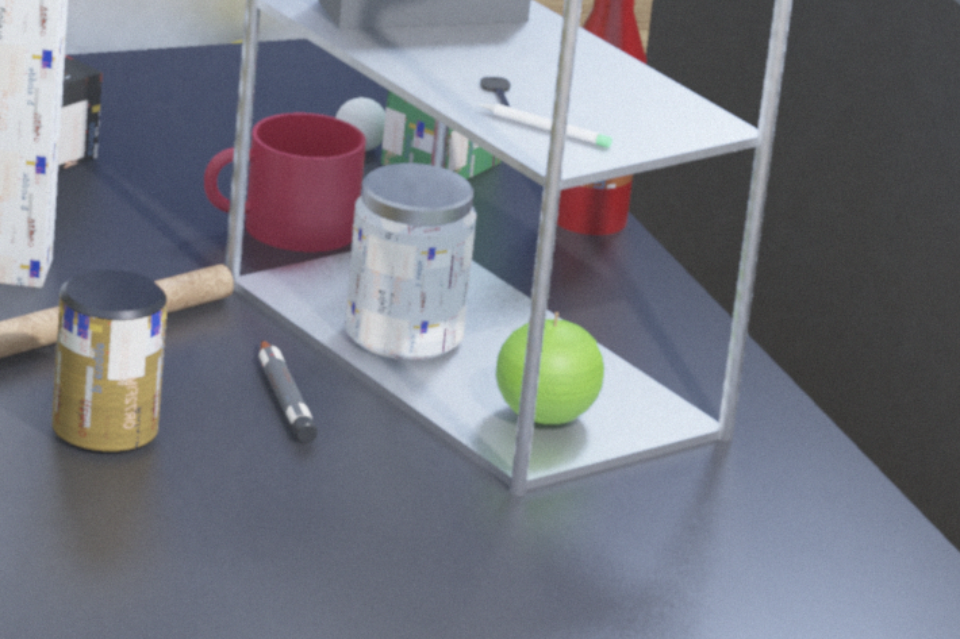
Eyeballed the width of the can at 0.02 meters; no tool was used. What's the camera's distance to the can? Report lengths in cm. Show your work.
Real size ~ 7.2 cm
Opposite edges: (56, 358), (161, 365)
Apparent size = sqrt((161 - 56)**2 + (365 - 358)**2) = 105 px
Focal length ~ 4480 px
Depth = focal length * real size / apparent size = 4480 * 7.2 / 105 = 307.2 cm
